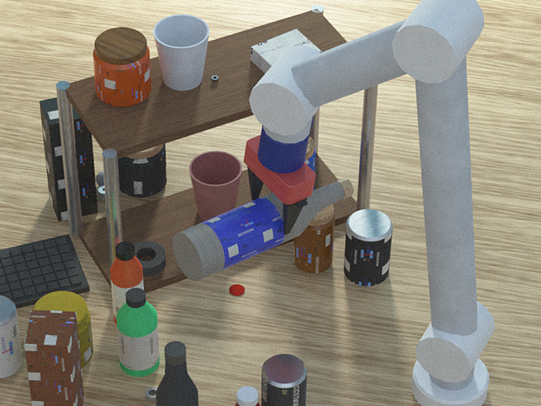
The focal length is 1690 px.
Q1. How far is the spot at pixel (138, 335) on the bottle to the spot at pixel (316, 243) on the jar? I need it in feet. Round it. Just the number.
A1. 1

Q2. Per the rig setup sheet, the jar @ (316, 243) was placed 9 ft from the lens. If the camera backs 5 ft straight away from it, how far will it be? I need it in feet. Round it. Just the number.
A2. 14

